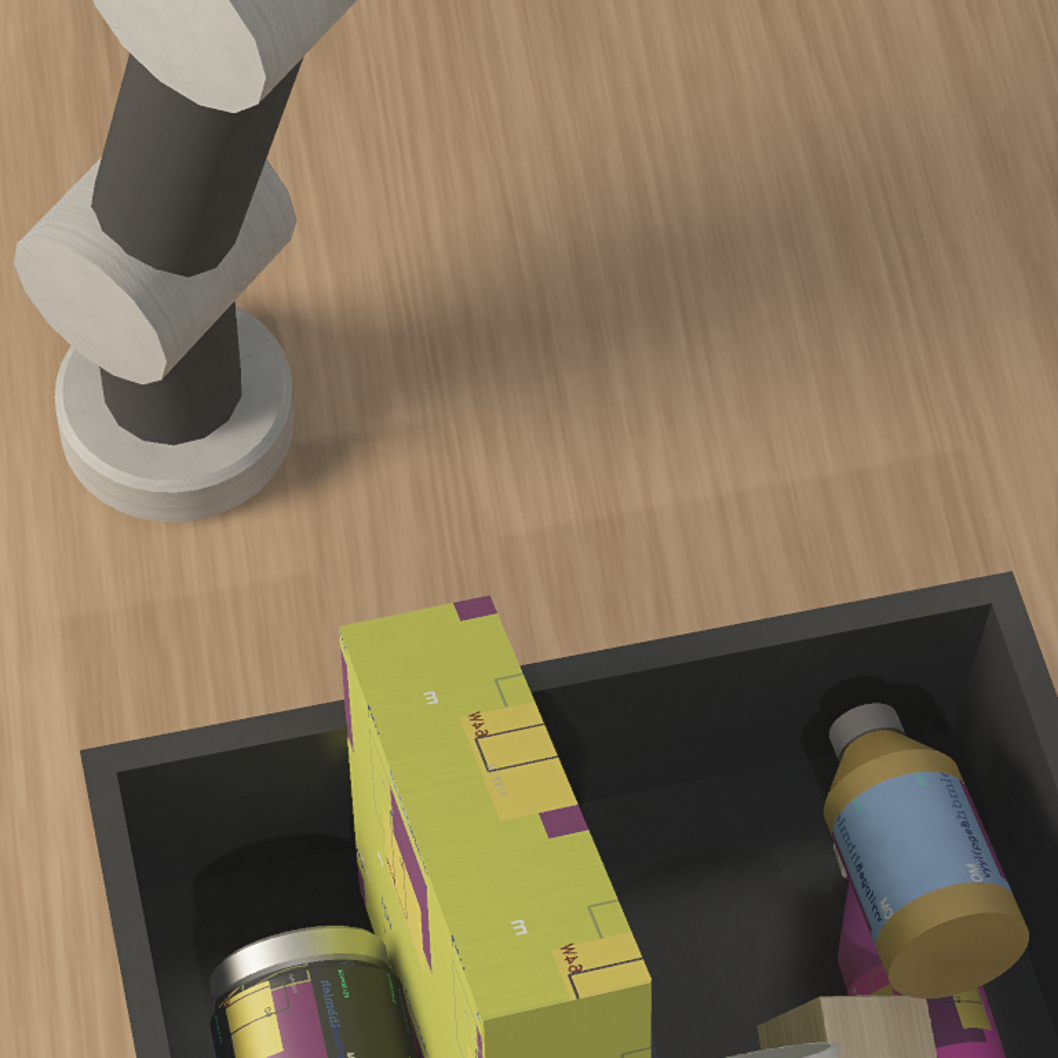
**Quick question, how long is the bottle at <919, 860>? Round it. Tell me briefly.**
Probably 13cm.

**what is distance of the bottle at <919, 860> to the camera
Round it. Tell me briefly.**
Around 132cm.

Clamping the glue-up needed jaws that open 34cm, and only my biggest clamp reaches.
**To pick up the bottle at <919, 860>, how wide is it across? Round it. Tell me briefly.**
Something like 6cm.

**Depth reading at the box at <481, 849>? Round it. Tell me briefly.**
124cm or so.

